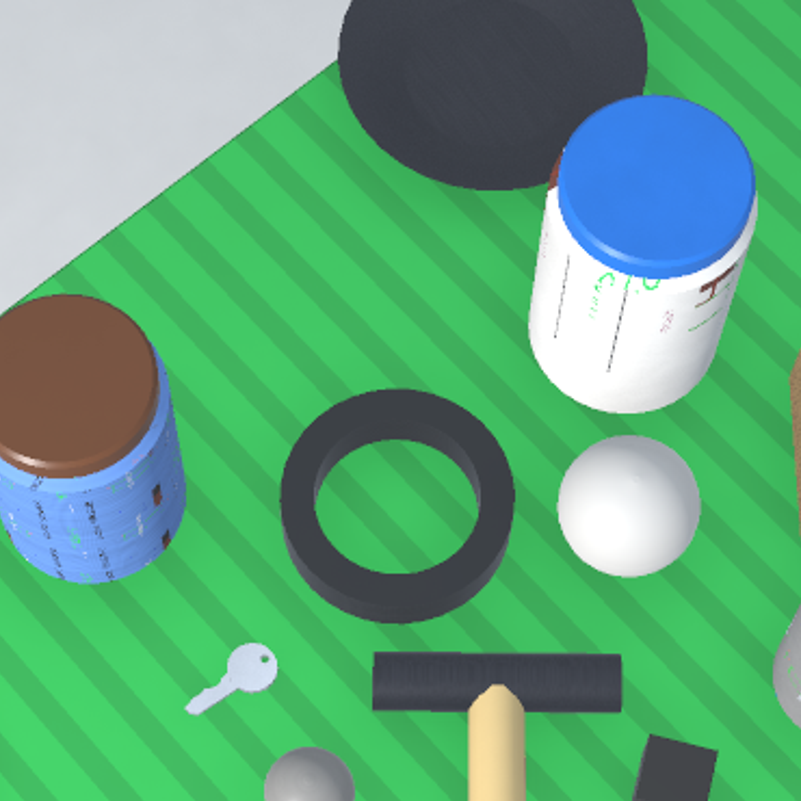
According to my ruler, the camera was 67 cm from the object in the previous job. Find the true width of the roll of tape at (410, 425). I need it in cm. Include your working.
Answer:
Depth: about 112.3 cm
Opposite edges: (280, 505), (514, 505)
Apparent size = 514 - 280 = 234 px
Focal length: about 2470 px
Physical size = depth * apparent size / focal length = 112.3 * 234 / 2470 = 10.6 cm
